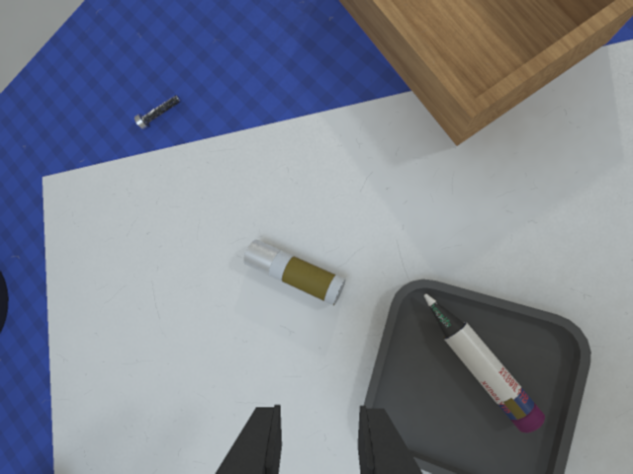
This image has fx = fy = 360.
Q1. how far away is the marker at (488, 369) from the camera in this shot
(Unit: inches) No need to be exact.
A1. Close to 8 inches.

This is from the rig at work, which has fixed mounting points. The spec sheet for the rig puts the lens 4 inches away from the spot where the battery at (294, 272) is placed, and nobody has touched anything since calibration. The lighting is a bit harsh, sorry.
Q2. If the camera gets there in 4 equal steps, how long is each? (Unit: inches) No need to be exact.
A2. It works out to 1 inch.

